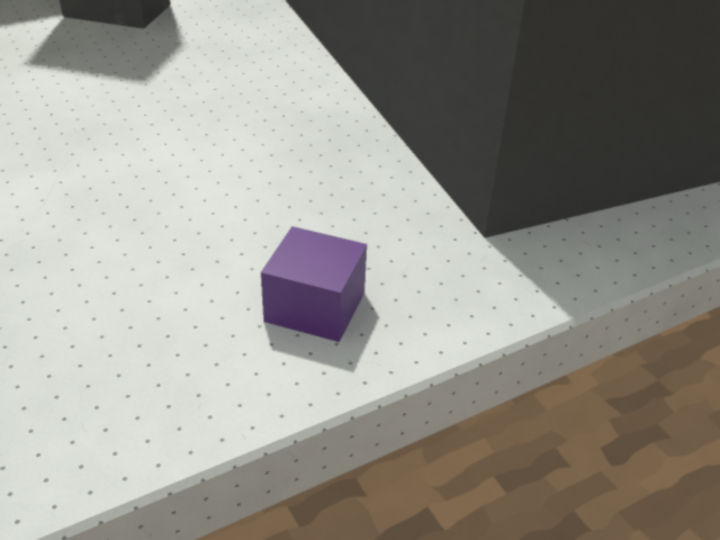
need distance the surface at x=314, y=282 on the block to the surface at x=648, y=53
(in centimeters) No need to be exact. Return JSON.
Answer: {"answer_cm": 15}
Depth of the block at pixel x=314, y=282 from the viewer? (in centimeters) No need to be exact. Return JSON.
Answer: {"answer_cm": 26}
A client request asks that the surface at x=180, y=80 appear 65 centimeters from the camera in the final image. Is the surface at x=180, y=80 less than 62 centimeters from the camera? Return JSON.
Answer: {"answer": true}
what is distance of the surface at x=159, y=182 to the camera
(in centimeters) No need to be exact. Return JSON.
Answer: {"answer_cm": 34}
